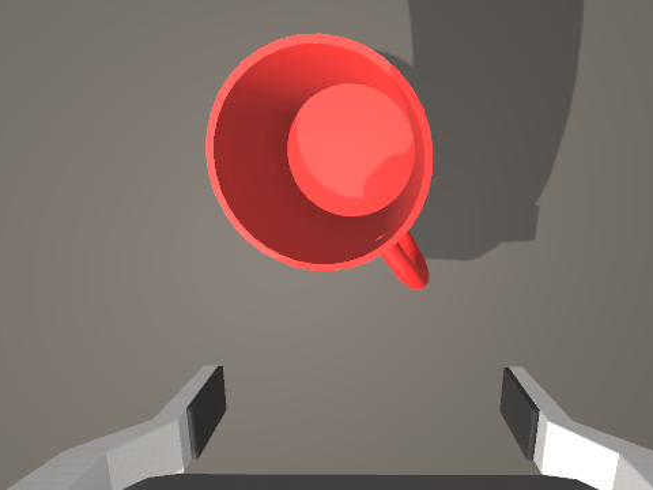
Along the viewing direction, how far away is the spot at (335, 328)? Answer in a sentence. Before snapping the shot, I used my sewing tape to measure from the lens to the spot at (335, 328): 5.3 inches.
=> Seen from the camera, the spot at (335, 328) lies at a depth of 5.3 inches.
